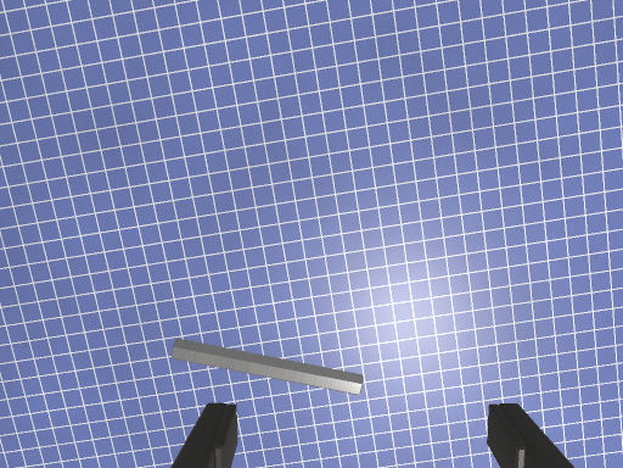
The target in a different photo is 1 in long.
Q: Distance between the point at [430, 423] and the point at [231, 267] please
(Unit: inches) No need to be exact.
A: ~5 in
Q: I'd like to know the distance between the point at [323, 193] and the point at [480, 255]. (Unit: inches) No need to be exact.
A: Roughly 3 in.
